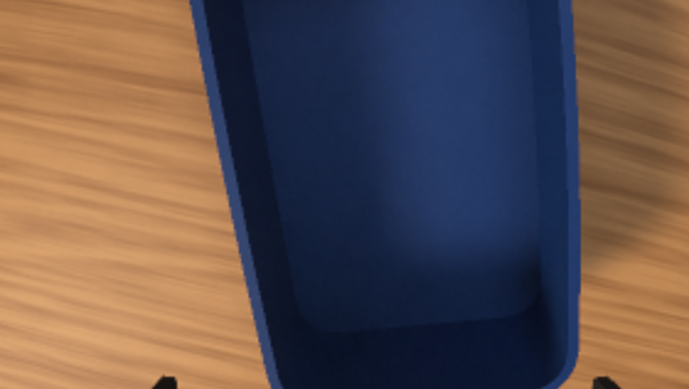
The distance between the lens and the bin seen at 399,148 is 0.27m.
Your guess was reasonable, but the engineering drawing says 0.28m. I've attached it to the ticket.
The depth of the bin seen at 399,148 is 0.28m.
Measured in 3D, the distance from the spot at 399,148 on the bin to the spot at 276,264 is 0.06m.
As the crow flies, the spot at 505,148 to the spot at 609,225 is 0.06m.
